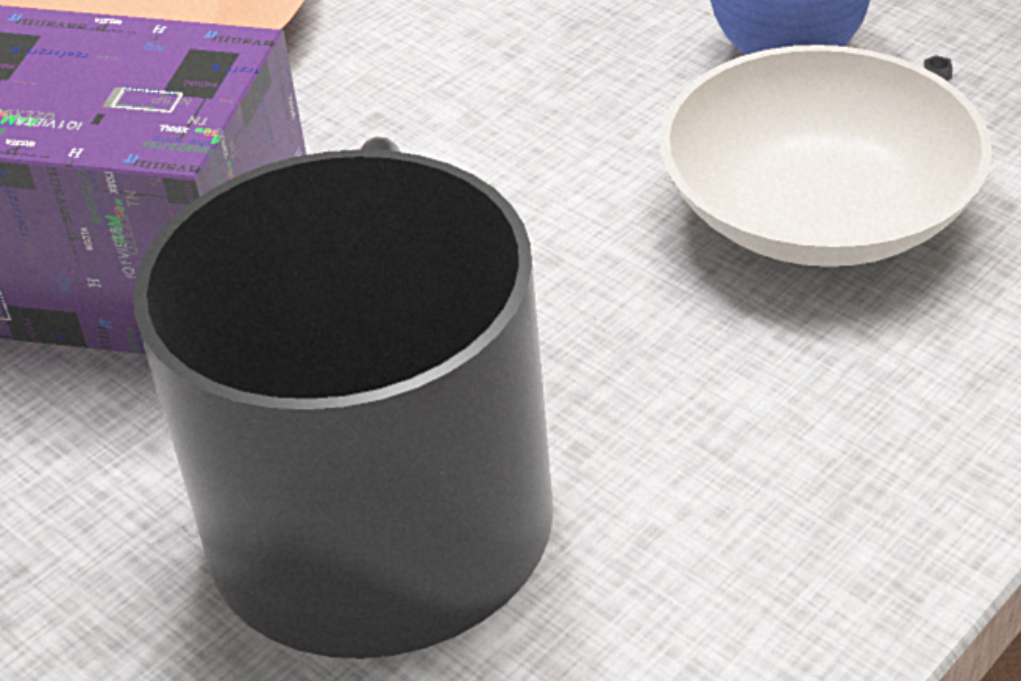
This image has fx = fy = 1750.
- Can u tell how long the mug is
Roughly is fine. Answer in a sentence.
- The longest visible dimension of the mug is 13 centimeters.
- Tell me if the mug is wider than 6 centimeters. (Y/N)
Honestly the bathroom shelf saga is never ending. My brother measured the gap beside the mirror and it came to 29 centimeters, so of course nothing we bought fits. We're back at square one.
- Y.
